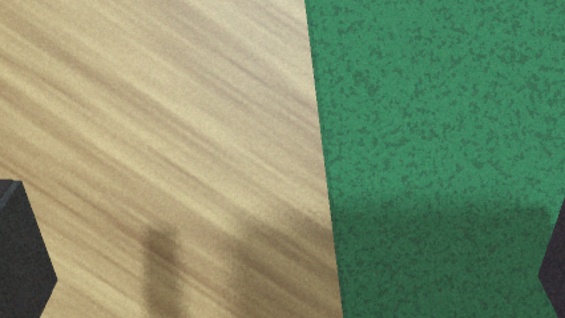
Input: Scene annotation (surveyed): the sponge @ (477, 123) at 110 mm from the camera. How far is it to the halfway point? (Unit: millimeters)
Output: 55 mm
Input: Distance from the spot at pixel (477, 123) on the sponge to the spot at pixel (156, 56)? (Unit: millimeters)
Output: 85 mm
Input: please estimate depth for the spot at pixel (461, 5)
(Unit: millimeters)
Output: 109 mm
